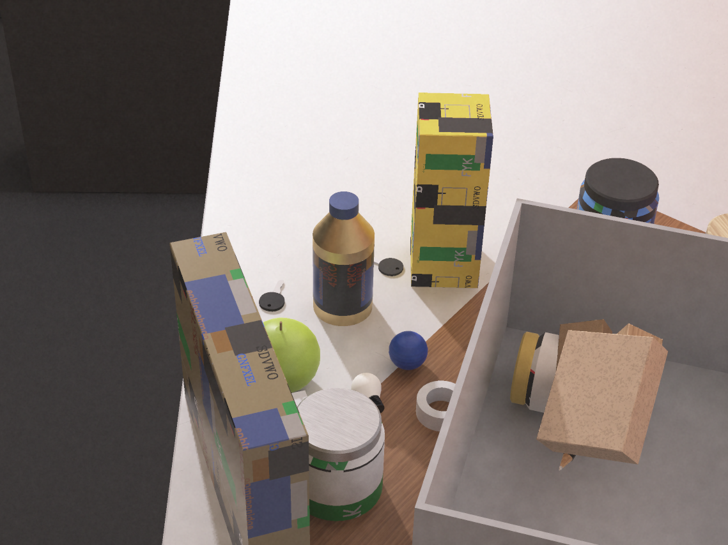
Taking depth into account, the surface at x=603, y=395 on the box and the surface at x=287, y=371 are 31.4 cm apart.
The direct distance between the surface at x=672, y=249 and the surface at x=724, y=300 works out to 7.8 cm.
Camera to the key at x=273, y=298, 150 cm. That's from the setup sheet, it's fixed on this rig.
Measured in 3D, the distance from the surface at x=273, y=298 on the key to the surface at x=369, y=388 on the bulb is 19.5 cm.
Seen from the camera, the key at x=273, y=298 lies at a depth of 150 cm.
